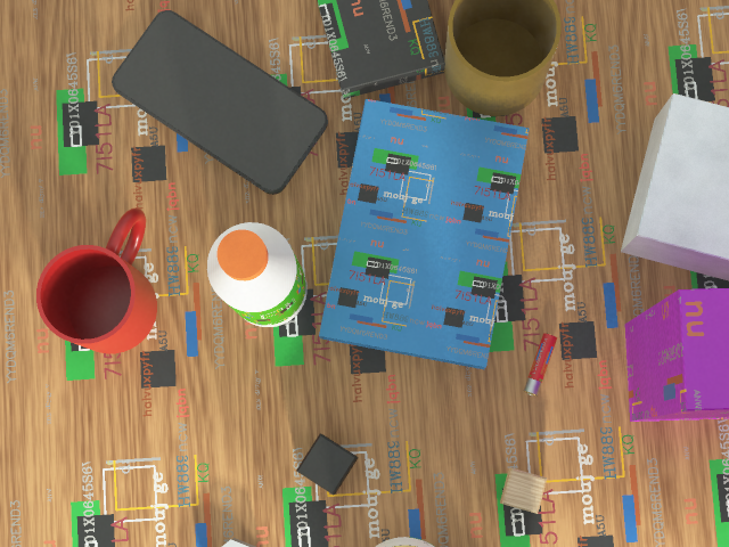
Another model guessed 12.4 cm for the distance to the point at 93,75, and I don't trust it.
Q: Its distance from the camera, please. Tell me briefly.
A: The depth of the point at 93,75 is 102.9 cm.
